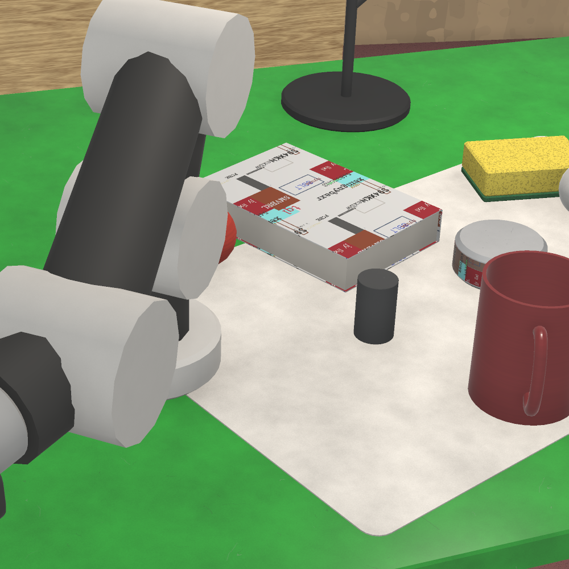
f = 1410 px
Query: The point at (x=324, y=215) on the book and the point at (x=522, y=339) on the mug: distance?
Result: 12.1 inches.
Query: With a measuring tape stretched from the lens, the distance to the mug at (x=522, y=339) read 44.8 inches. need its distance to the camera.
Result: 44.8 inches.
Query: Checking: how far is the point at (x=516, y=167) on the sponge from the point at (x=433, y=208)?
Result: 5.6 inches.
